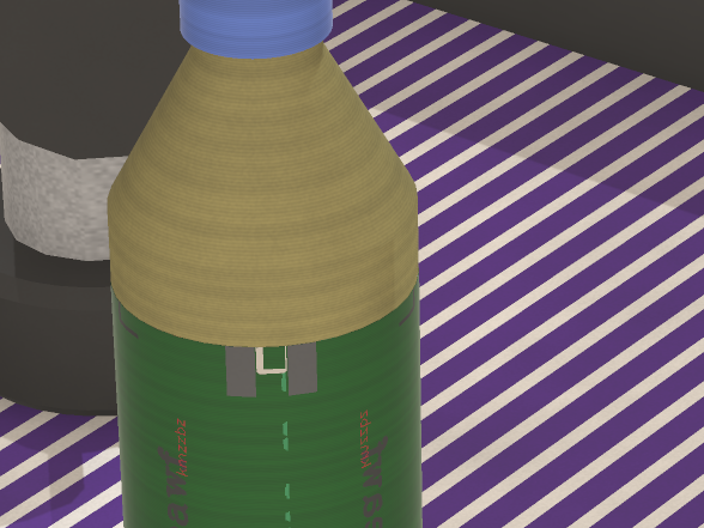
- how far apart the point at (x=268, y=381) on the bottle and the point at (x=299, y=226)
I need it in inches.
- approx. 1.3in
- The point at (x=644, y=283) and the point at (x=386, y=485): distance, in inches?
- approx. 8.4in
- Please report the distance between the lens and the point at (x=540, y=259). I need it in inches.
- approx. 42in
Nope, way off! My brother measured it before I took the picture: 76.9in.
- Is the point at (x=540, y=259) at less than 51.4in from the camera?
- nope
